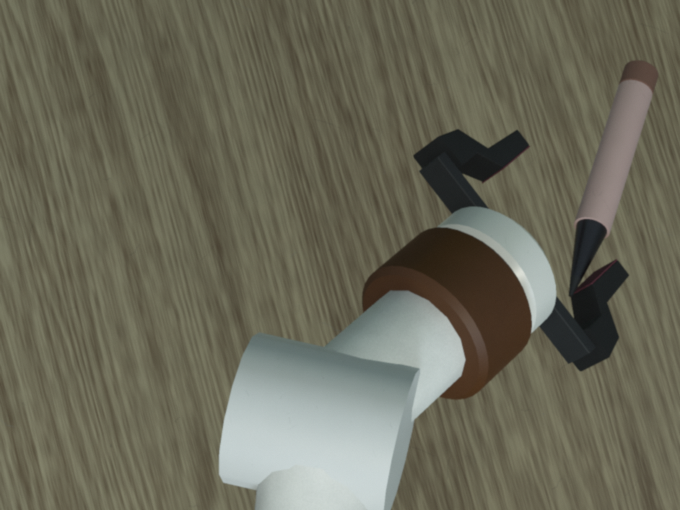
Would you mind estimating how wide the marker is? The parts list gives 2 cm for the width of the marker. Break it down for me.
Real span = 2.0 cm (from the question)
Answer: 2.0 cm
